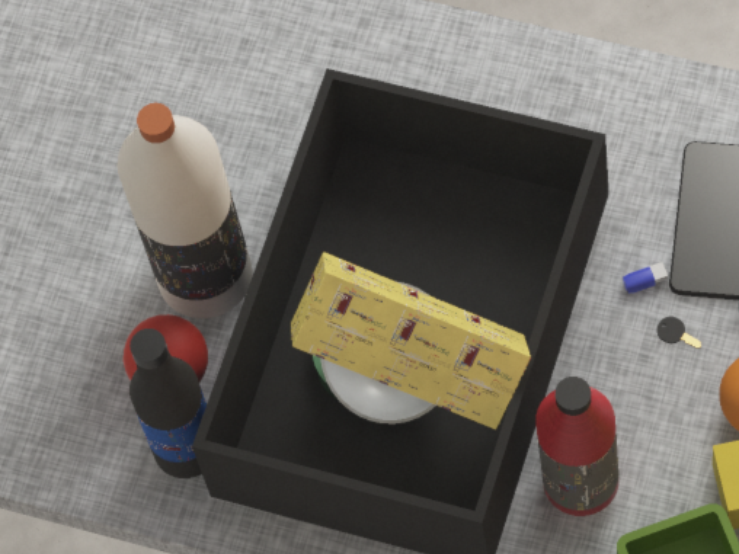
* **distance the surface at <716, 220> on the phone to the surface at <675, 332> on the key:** 11 centimeters
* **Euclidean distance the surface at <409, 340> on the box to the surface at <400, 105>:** 27 centimeters
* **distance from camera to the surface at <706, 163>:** 306 centimeters
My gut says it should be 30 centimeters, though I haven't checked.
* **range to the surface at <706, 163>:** 306 centimeters
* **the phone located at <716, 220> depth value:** 304 centimeters
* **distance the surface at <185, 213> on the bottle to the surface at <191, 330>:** 16 centimeters
